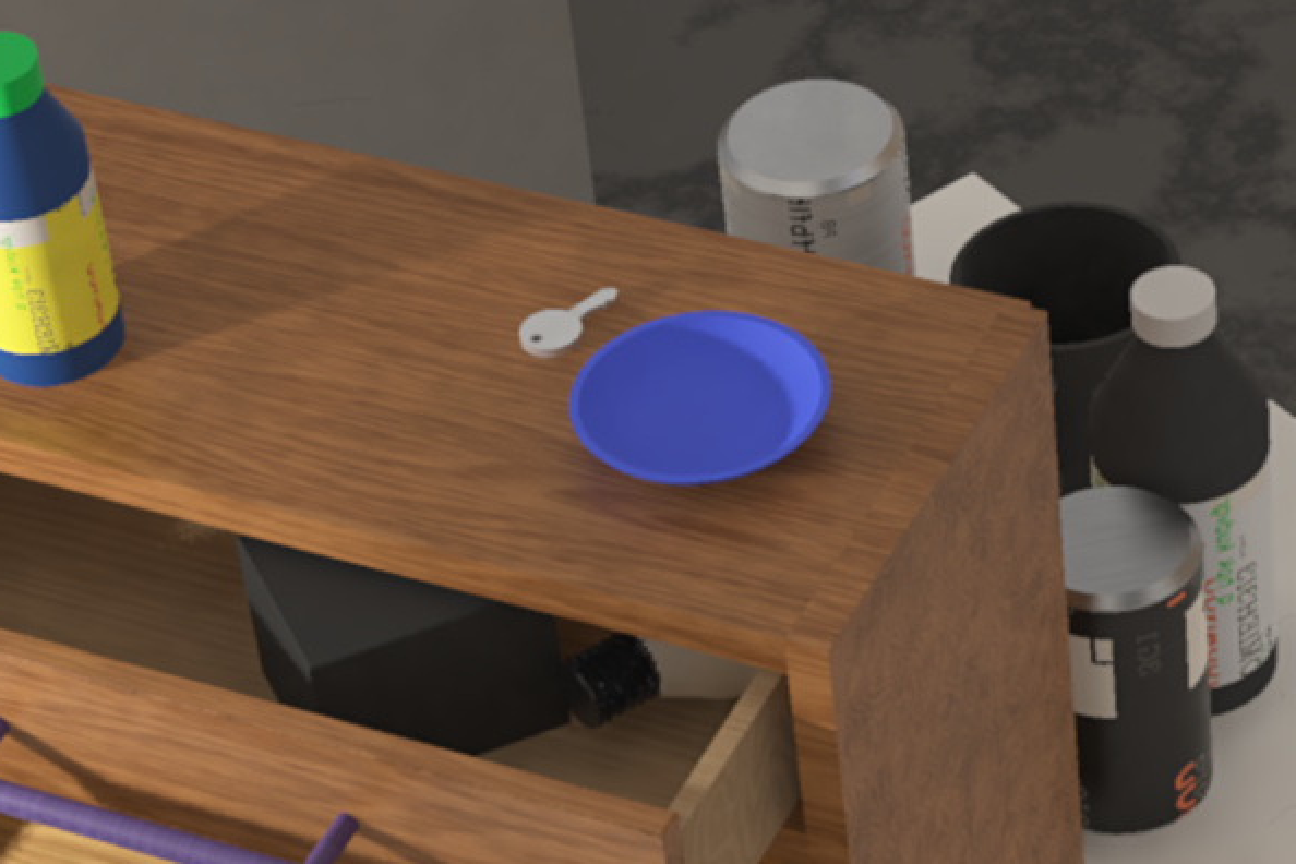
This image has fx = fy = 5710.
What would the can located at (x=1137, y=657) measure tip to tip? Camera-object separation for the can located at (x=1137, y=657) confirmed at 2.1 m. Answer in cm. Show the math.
Distance = 210.0 cm (as stated)
Endpoints: (1128, 487), (1151, 829)
Size in the image = √((1151 − 1128)² + (829 − 487)²) = 343 px
Real size = distance × size in the image ÷ focal length = 210.0 × 343 ÷ 5710 = 12.6 cm
